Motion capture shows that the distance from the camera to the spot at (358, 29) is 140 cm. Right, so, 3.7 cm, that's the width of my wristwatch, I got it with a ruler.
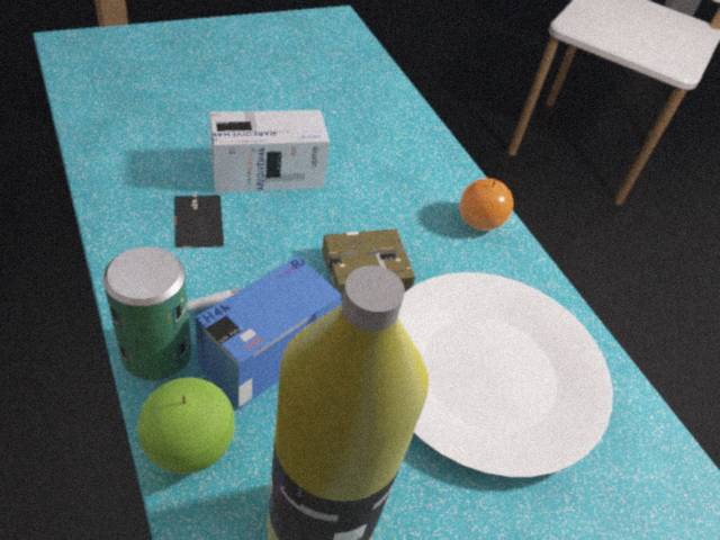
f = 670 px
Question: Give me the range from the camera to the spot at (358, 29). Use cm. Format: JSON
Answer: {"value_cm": 140}

